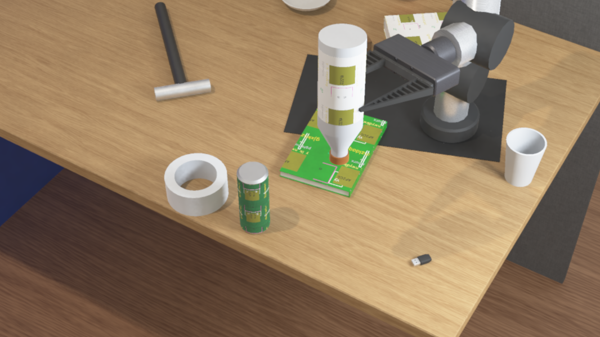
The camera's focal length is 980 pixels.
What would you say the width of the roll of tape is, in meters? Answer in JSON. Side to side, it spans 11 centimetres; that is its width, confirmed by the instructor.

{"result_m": 0.11}

